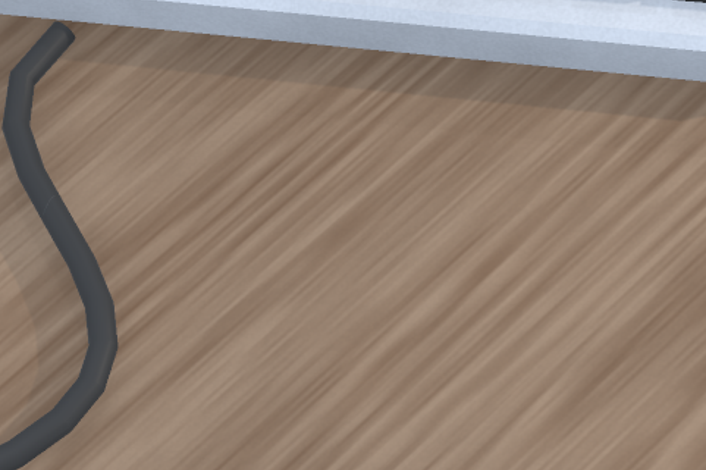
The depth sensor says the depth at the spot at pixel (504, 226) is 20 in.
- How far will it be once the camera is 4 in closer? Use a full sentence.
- Going by the figure you gave, it's 16 in.
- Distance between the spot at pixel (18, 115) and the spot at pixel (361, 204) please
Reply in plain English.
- Straight-line distance, the spot at pixel (18, 115) to the spot at pixel (361, 204): 2.9 in.
